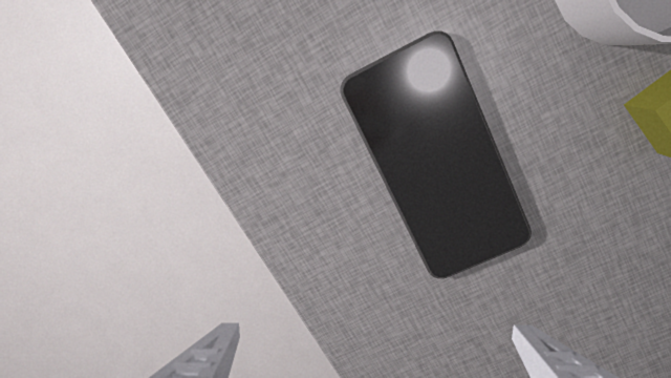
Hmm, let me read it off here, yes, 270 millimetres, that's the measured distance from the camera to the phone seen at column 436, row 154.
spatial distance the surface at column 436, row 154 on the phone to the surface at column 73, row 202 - 1162 millimetres
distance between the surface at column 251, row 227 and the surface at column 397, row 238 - 100 millimetres
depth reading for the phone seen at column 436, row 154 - 270 millimetres
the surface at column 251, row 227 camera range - 298 millimetres
